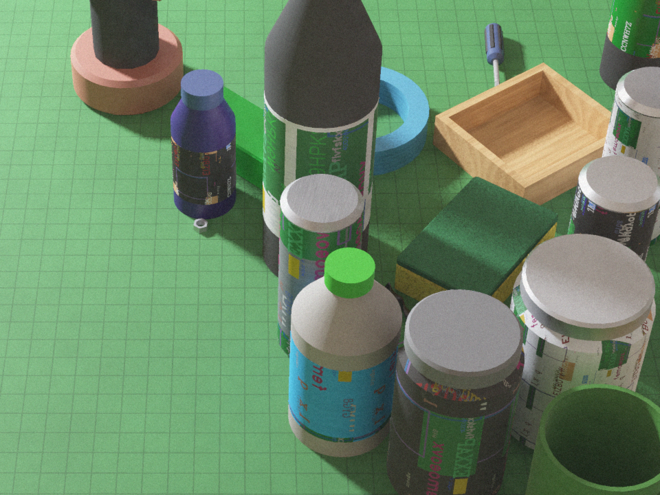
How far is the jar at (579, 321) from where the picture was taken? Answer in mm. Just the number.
952
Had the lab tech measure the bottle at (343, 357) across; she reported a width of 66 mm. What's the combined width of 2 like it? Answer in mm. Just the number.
132
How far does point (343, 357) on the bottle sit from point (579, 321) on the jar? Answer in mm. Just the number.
142
